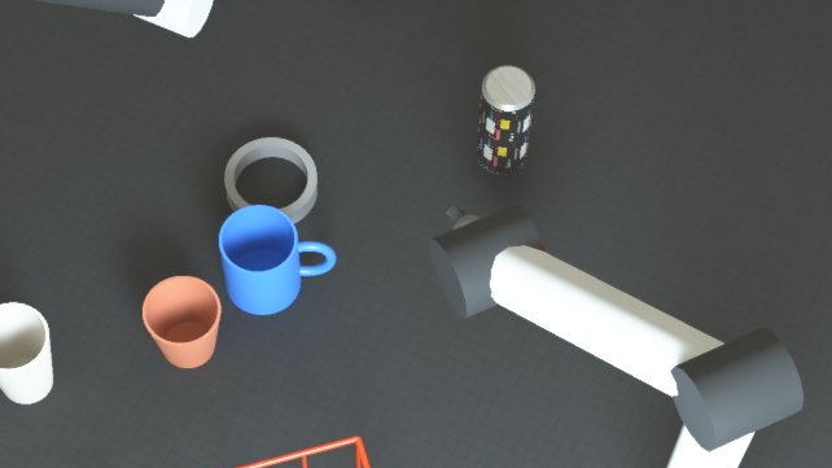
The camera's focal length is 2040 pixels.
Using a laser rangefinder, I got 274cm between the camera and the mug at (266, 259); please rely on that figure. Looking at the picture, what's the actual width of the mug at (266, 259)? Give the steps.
Distance ≈ 274.0 cm, as given
Edges: (227, 220), (298, 291)
Span in pixels = √((298 − 227)² + (291 − 220)²) = 100 px
Actual span = distance × span in pixels ÷ focal length = 274.0 × 100 ÷ 2040 = 13.4 cm
